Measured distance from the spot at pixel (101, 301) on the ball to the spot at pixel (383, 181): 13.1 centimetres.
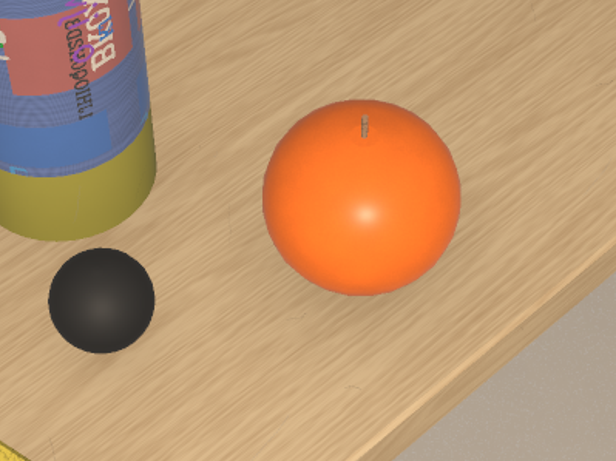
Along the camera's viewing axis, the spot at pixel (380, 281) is 68.8 centimetres out.
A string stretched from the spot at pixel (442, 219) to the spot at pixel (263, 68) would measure 17.7 centimetres.
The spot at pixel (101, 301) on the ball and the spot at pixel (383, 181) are 13.1 centimetres apart.
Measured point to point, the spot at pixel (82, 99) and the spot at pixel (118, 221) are 9 centimetres apart.
